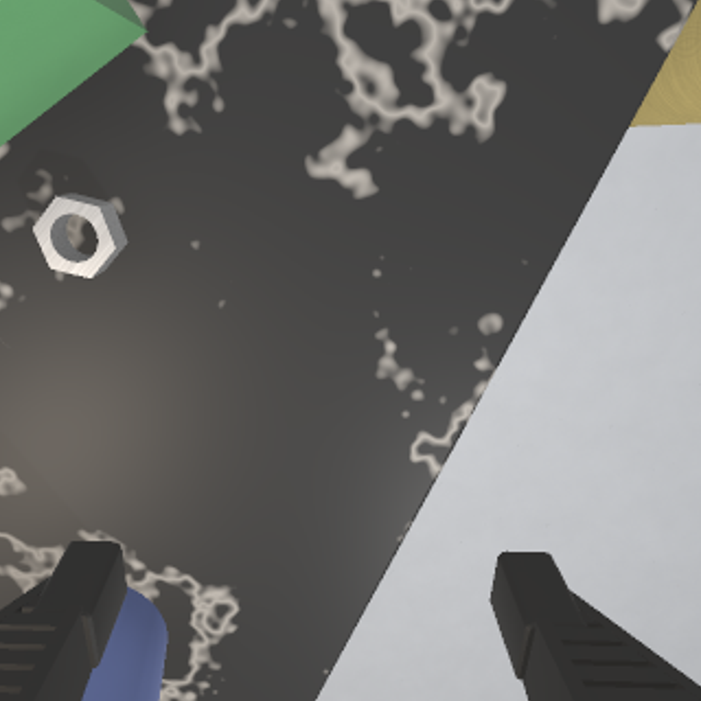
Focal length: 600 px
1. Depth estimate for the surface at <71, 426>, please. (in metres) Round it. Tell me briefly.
0.24 m or so.
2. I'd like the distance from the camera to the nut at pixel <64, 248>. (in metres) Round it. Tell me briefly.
The camera is 0.21 m from the nut at pixel <64, 248>.
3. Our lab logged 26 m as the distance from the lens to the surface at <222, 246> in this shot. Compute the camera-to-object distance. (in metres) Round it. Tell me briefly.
It looks closer to 0.22 m, so I'd double-check that 26 m.
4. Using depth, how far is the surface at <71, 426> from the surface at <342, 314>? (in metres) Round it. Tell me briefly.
Roughly 0.12 m.
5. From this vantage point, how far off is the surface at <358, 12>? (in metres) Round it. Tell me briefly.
Estimated at 0.2 m.
